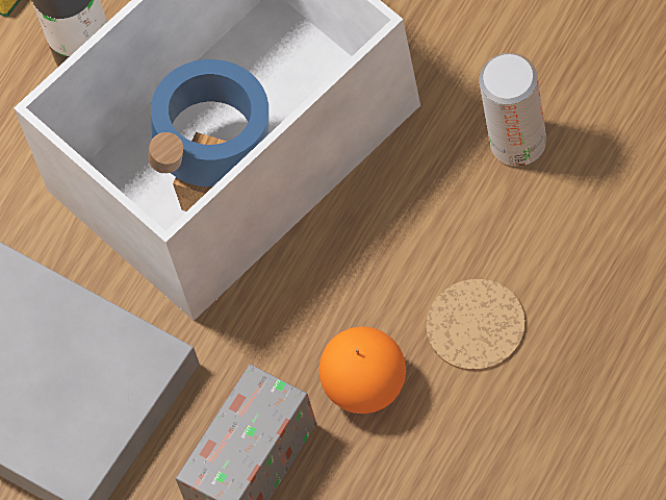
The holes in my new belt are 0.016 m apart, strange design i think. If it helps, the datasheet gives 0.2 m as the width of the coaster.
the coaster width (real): 0.2 m
